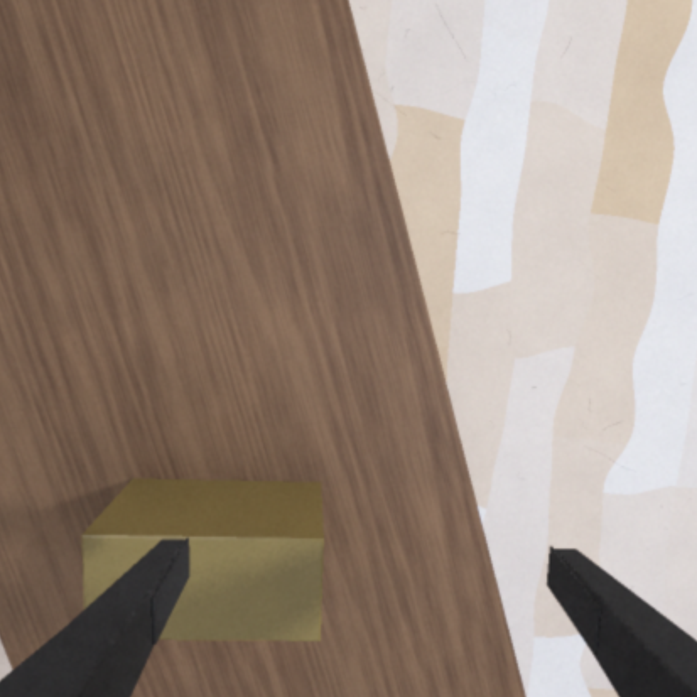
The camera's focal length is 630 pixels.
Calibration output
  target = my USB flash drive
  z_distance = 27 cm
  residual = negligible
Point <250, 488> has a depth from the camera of 27 cm.
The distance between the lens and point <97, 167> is 27 cm.
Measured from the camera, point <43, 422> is 27 cm away.
